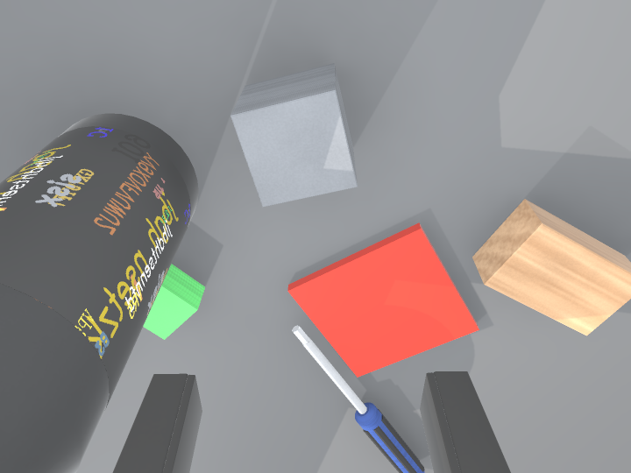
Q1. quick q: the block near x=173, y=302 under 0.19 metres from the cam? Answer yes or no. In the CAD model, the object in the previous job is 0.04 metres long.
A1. No

